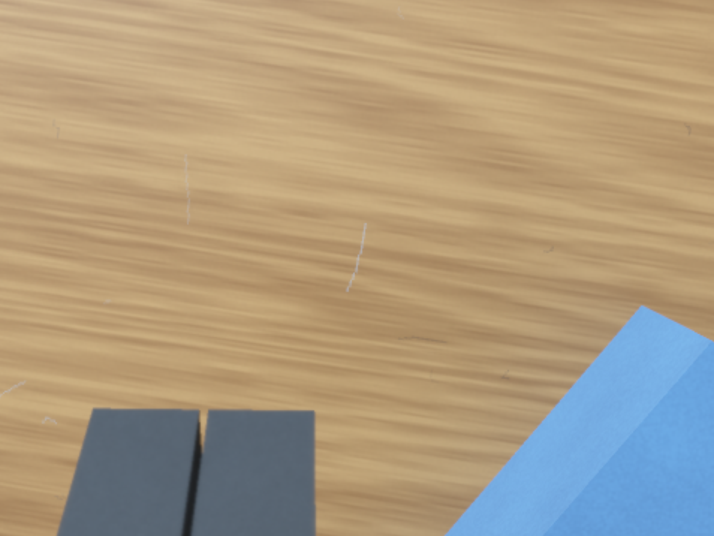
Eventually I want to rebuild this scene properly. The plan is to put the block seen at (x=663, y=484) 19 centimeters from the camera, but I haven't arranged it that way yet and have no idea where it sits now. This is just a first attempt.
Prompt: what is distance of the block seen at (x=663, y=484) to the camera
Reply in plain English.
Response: 15.3 centimeters from the camera.

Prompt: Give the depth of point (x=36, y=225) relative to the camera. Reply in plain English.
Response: That's 18.4 centimeters.

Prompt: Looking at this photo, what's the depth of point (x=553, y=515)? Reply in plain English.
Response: It's about 15.6 centimeters away.

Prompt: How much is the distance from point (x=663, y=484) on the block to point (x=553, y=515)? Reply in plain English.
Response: I'd say 1.8 centimeters.

